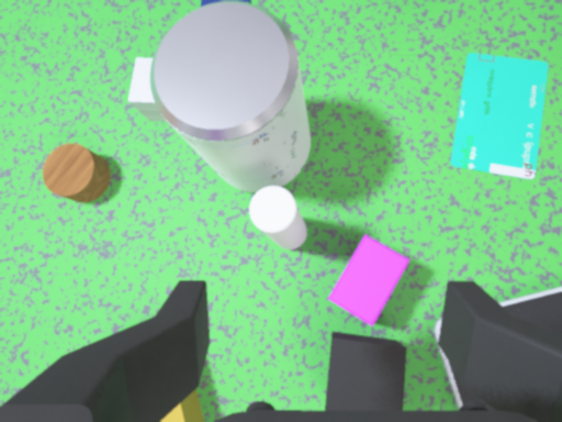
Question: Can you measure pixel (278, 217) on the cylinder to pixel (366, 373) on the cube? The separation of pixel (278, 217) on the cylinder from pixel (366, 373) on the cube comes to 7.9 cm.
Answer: 7.9 cm

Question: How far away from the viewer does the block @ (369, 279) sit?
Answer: ~18.6 cm

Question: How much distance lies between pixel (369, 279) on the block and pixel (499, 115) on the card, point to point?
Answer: ~12.1 cm

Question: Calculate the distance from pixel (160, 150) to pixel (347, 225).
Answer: ~11.9 cm

